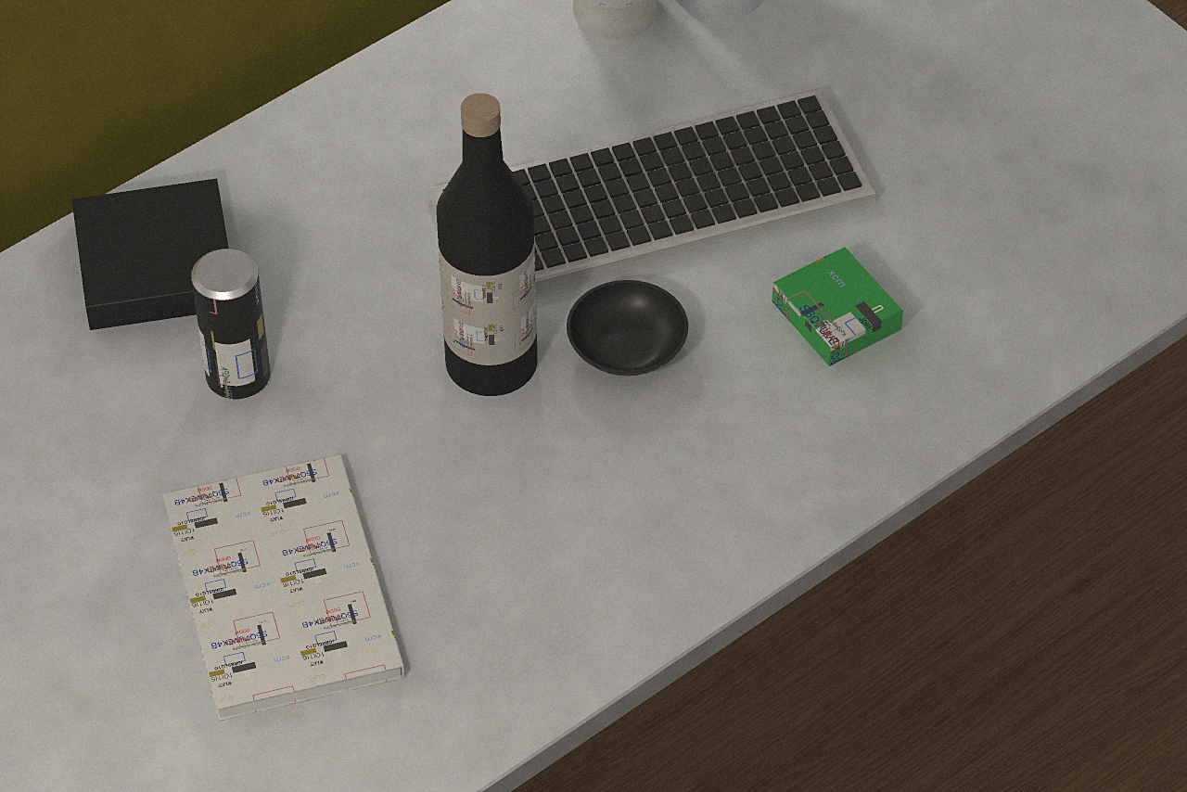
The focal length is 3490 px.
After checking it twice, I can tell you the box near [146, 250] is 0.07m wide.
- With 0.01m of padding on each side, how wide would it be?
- 0.09m
